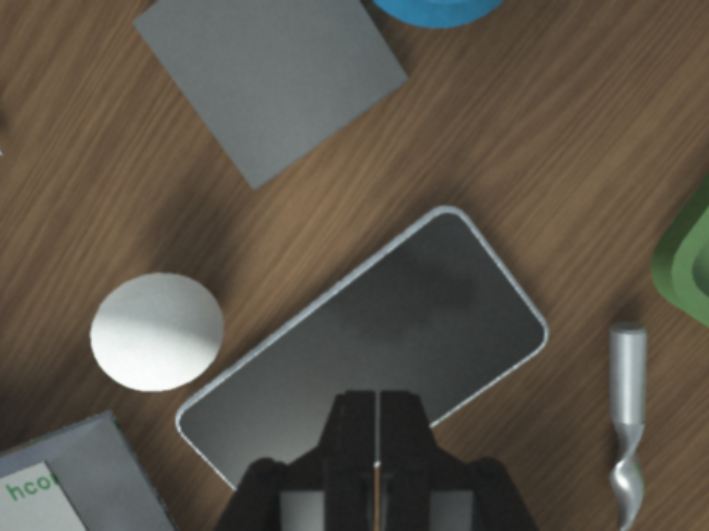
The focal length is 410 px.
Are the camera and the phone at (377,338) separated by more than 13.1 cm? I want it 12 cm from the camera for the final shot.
yes
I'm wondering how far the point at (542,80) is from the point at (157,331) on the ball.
15.3 cm
